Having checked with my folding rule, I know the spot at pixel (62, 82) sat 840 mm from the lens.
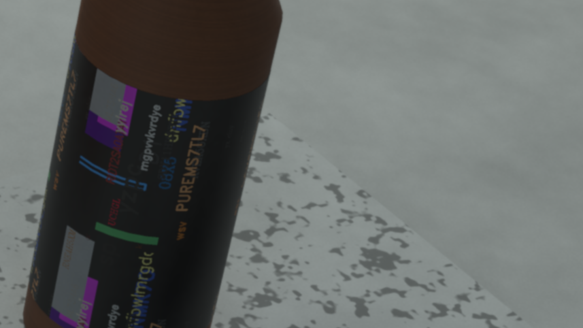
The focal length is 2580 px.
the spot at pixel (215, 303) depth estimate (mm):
720
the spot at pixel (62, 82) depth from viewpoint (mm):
840
